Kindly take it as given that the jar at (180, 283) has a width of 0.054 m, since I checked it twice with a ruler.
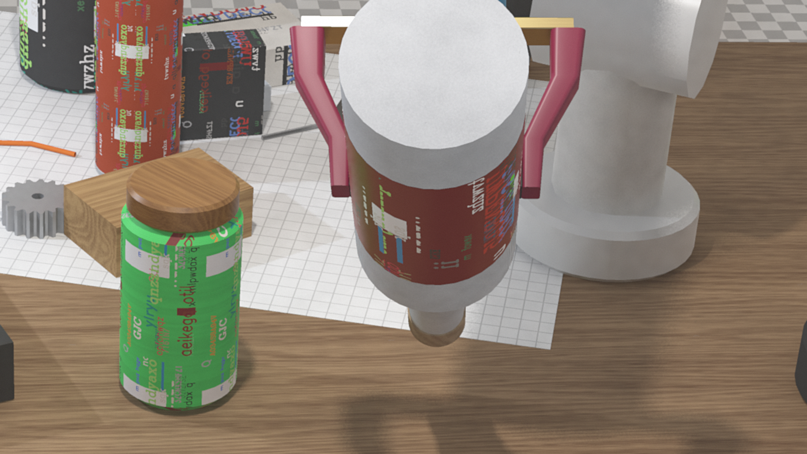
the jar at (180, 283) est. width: 0.054 m.
